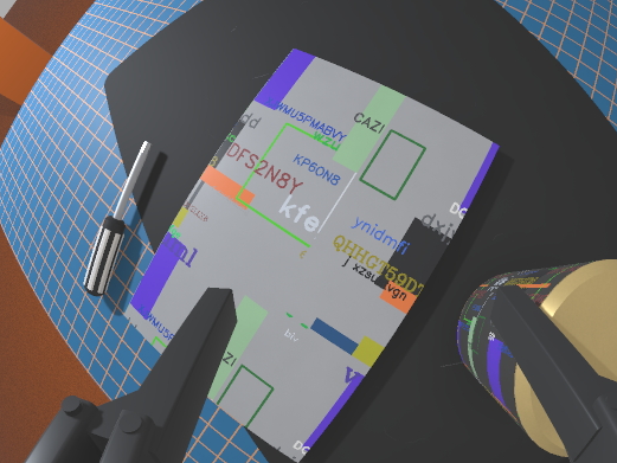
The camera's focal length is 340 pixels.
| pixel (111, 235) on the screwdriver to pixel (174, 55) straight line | 0.178 m |
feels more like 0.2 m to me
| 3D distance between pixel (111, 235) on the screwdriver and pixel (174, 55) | 0.178 m |
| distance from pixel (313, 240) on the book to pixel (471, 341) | 0.11 m |
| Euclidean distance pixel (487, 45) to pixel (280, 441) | 0.325 m |
